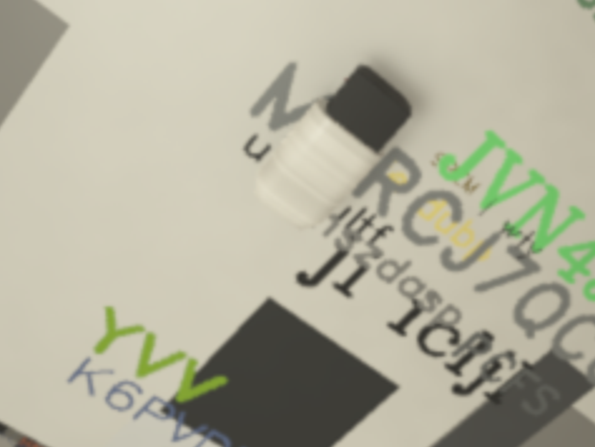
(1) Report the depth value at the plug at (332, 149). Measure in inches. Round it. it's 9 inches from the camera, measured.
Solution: 9
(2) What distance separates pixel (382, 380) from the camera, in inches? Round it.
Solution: 11
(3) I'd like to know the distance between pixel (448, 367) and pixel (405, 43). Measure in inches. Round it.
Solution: 5
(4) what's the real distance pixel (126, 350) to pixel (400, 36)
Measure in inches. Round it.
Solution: 6
